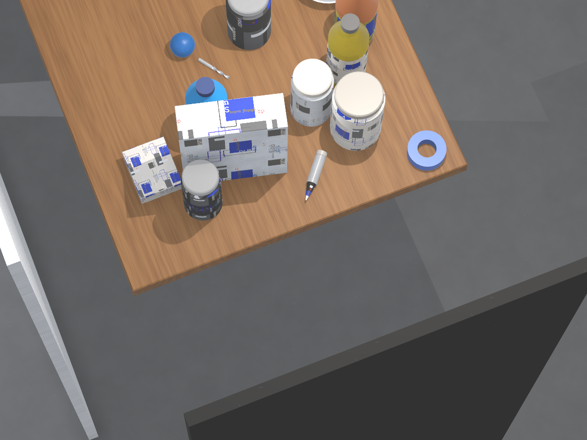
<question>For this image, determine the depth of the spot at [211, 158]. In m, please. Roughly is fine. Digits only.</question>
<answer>2.9</answer>
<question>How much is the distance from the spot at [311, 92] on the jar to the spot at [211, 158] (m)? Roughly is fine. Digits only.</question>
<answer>0.2</answer>
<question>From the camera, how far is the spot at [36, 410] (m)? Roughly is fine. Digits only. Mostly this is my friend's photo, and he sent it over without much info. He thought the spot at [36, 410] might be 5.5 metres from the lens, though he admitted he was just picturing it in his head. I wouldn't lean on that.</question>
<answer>3.7</answer>
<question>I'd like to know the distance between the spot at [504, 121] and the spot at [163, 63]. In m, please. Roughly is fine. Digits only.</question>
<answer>1.1</answer>
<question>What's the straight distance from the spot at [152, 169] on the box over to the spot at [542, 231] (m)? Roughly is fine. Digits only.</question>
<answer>1.2</answer>
